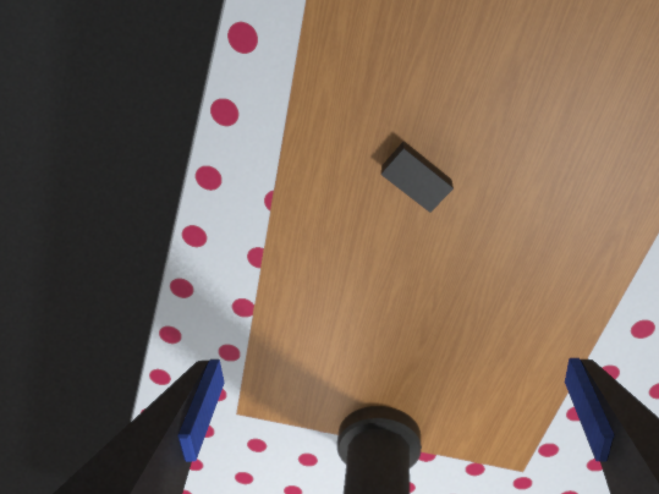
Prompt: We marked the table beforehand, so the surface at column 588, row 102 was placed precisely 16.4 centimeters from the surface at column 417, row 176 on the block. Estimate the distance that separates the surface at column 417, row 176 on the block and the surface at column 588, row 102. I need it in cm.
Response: 16.4 centimeters

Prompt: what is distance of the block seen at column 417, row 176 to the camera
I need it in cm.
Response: 49 centimeters

